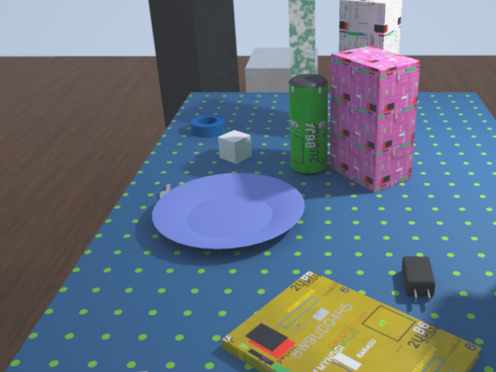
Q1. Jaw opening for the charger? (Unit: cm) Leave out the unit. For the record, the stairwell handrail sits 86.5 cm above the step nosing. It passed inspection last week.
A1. 3

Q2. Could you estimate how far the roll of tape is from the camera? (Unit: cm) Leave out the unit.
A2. 92.8

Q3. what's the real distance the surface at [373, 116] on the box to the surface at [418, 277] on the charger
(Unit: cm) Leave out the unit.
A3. 23.6

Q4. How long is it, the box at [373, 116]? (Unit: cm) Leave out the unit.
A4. 19.1

